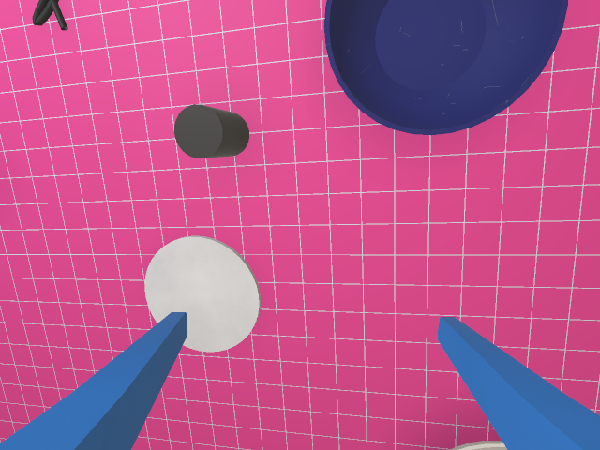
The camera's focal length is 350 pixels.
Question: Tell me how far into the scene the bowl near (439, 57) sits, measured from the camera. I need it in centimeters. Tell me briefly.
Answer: That's 22.4 cm.

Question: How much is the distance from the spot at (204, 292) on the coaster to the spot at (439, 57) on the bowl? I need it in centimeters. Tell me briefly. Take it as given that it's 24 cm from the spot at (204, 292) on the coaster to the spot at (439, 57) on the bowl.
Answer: It's 24 cm.

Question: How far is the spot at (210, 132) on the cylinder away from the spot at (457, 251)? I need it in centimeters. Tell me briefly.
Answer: It comes to 18.4 cm.

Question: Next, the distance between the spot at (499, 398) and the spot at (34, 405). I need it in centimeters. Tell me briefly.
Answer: It comes to 44.1 cm.

